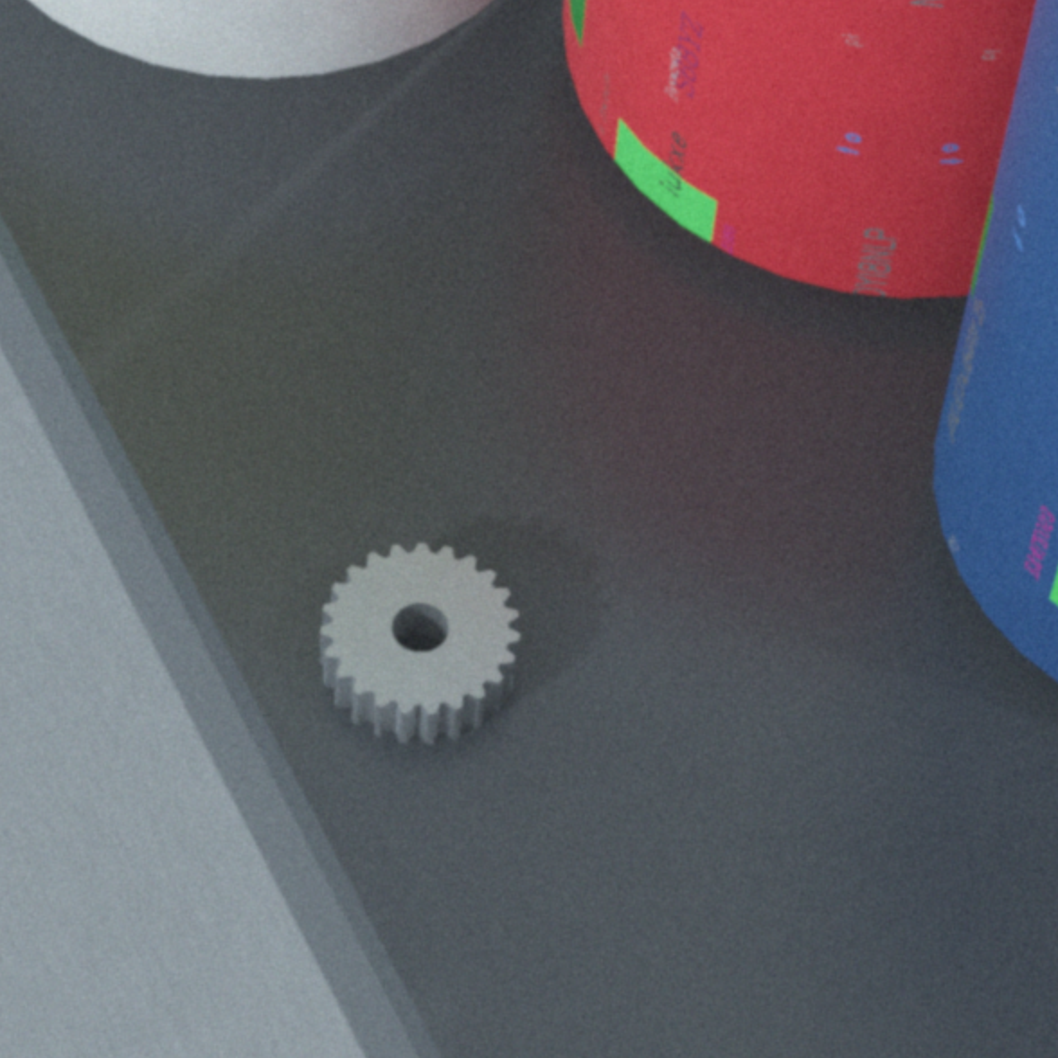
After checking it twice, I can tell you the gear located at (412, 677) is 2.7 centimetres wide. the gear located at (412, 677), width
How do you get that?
Physical span = 2.7 cm, as given
There's nothing to calculate: the width is 2.7 cm.
